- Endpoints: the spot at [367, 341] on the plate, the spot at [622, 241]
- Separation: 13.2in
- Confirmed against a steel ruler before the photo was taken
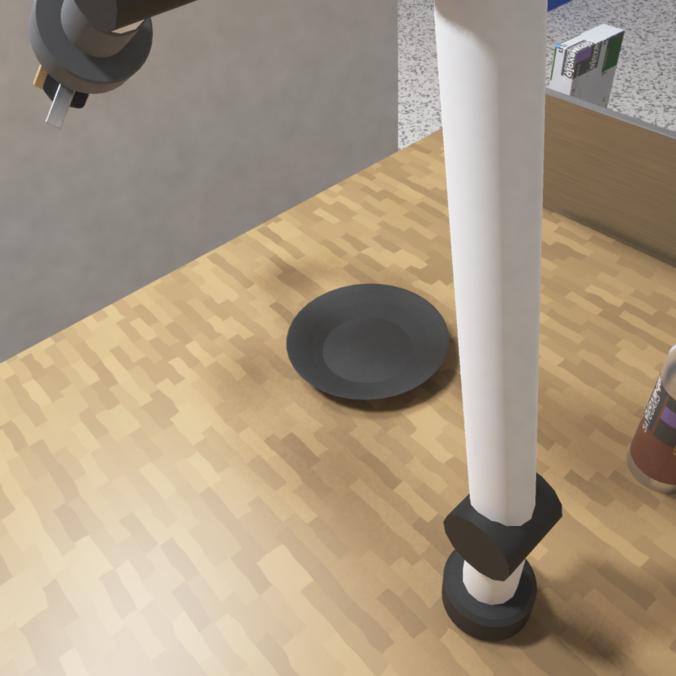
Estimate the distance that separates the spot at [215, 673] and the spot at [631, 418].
around 16.2in
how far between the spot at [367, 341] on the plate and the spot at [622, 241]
13.2in
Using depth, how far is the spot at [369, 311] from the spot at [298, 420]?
around 6.1in
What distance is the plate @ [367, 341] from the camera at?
around 27.3in
